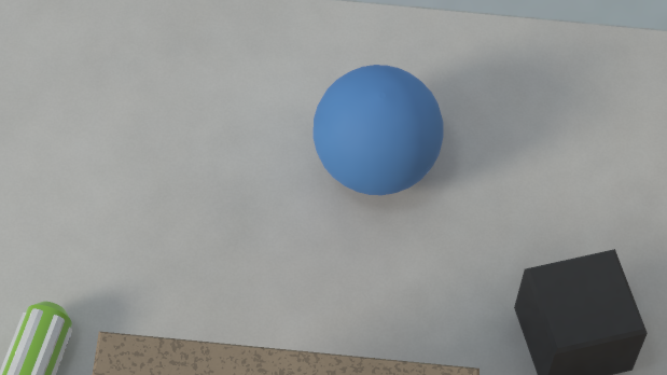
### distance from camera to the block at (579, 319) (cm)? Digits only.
62.7

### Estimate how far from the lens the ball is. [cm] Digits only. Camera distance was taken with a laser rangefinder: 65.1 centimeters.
65.1

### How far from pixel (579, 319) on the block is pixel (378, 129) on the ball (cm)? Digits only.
8.6

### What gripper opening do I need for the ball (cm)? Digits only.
4.2

